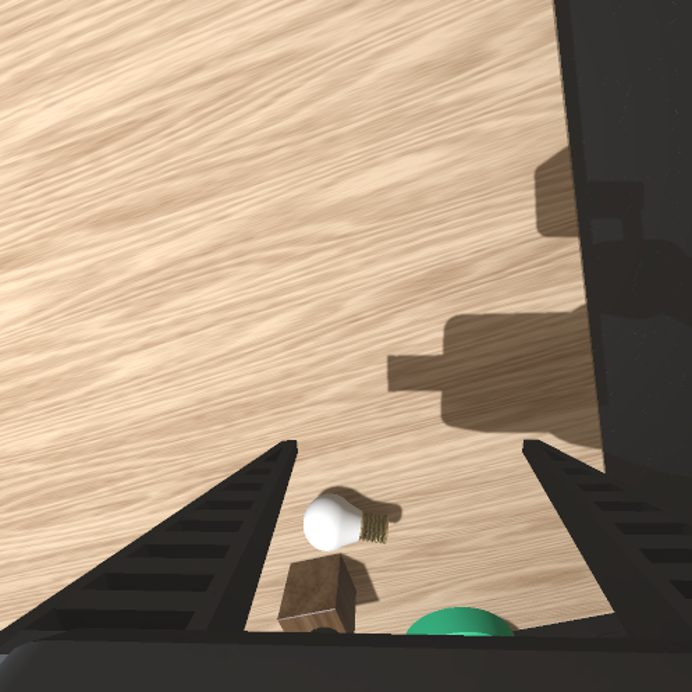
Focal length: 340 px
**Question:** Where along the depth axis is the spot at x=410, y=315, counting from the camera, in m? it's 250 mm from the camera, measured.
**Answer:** 0.25 meters.

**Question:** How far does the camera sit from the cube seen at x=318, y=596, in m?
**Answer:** ~0.299 meters.

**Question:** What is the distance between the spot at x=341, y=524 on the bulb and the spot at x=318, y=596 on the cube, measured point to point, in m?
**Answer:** ~0.081 meters.

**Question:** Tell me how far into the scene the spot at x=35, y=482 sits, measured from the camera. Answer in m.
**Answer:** ~0.327 meters.

